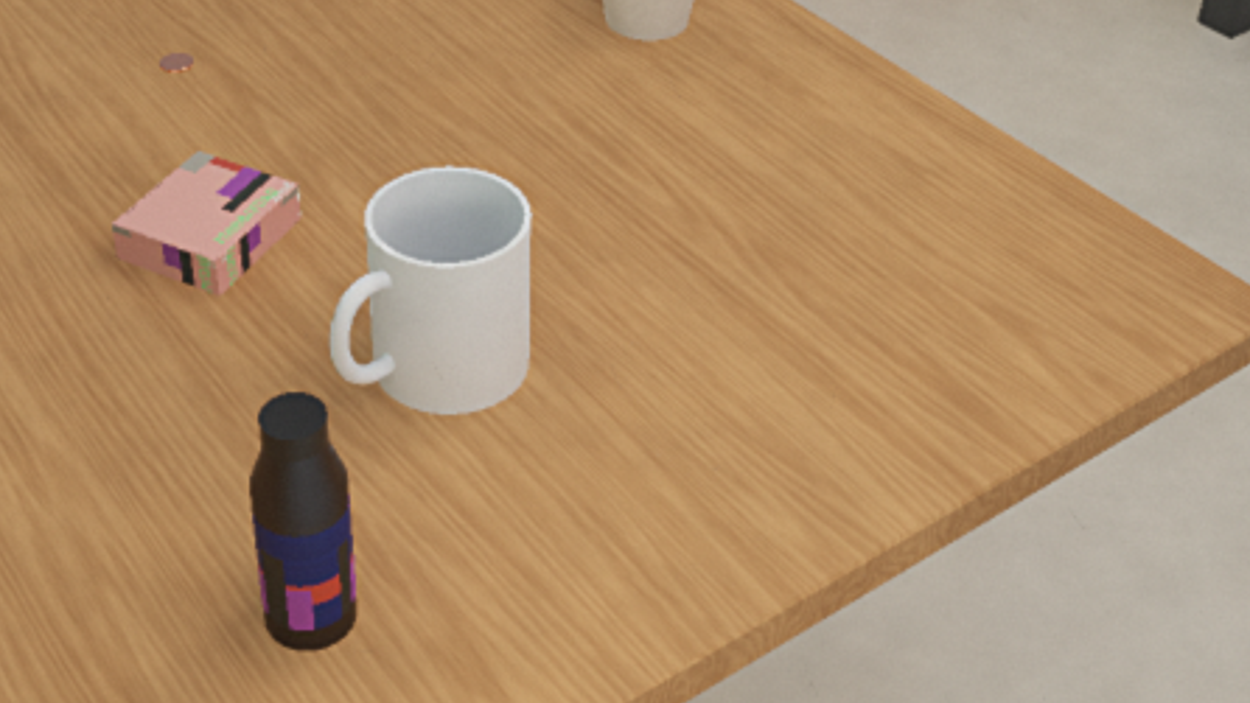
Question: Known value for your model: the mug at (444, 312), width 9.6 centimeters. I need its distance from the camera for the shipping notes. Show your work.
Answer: Real size = 9.6 cm (your figure)
Endpoints: (348, 291), (528, 291)
Size in the image = 528 - 348 = 180 px
Focal length: about 1740 px
Depth = focal length * real size / size in the image = 1740 * 9.6 / 180 = 92.8 cm
